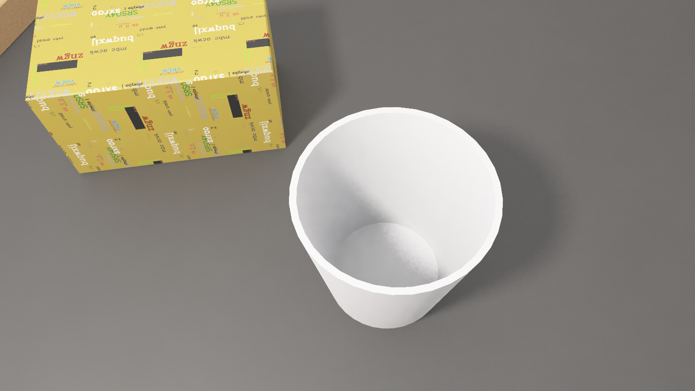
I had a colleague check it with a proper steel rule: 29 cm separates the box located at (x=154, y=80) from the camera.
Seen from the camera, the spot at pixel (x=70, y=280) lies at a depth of 31.4 cm.
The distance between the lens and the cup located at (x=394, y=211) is 31.6 cm.
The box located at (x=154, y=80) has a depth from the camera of 29 cm.
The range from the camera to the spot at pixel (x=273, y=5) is 40.4 cm.
